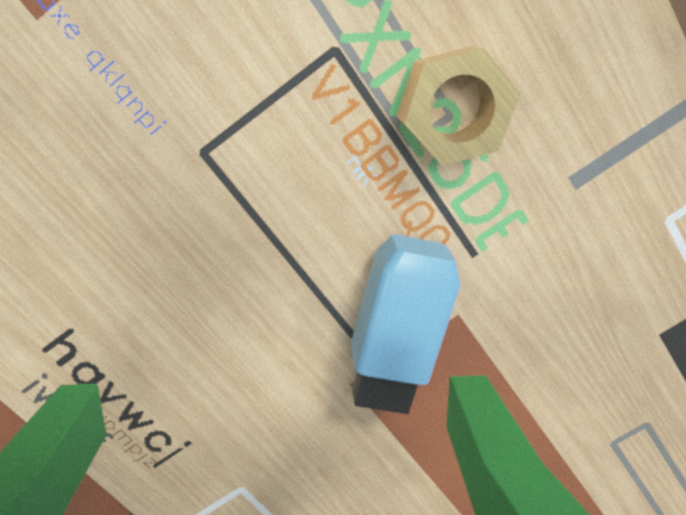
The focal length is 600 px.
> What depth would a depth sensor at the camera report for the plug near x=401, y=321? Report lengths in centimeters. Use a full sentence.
The range from the camera to the plug near x=401, y=321 is 16.4 cm.
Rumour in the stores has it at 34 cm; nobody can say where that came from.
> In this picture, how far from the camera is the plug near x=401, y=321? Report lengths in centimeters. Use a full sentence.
The plug near x=401, y=321 is at a depth of 16.4 cm.
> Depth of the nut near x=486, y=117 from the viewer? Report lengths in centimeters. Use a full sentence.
The distance between the lens and the nut near x=486, y=117 is 15.6 cm.
